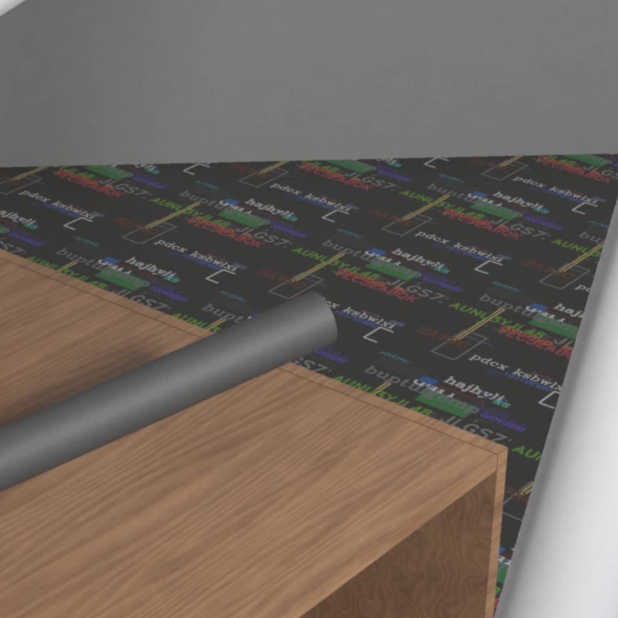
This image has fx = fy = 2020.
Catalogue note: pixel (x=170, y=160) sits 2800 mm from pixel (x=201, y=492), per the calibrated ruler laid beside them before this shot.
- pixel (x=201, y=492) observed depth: 591 mm
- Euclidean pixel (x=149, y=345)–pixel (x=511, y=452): 1928 mm
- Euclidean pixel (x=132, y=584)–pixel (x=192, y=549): 24 mm
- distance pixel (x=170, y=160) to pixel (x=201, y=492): 2800 mm
